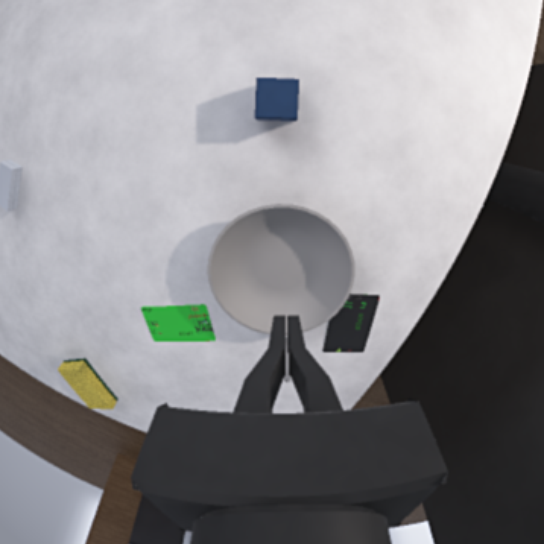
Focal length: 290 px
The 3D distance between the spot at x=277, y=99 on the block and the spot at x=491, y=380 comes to 632 millimetres.
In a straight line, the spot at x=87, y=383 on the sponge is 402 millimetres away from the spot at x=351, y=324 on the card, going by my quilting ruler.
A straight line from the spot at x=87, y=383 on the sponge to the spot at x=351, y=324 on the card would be 402 millimetres long.
